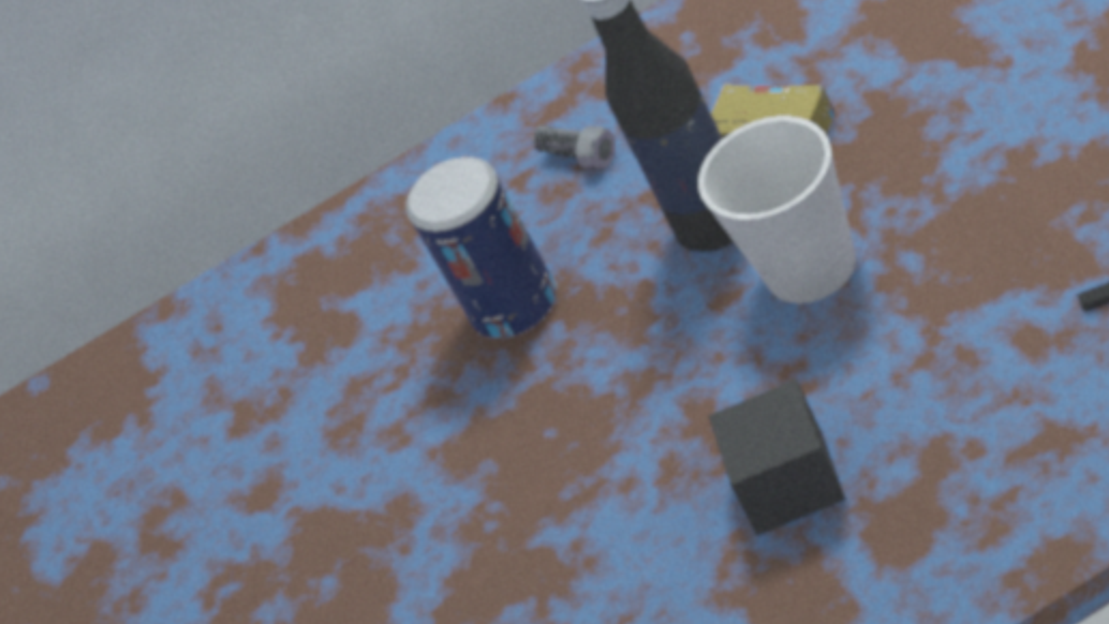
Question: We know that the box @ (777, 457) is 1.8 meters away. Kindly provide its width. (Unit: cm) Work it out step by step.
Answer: Distance from the camera ≈ 180.0 cm (as stated)
Endpoints: (729, 476), (822, 438)
Size in the image = sqrt((822 - 729)^2 + (476 - 438)^2) = 100 px
Focal length ≈ 3100 px
True size = distance from the camera * size in the image / focal length = 180.0 * 100 / 3100 = 5.8 cm
